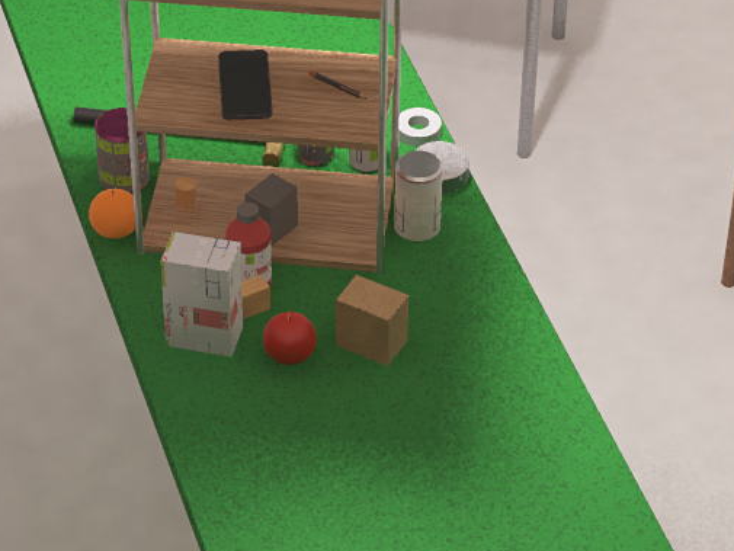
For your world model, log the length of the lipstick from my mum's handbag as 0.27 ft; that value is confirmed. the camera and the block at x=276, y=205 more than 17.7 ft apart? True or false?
False.
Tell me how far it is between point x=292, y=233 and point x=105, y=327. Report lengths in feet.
3.6
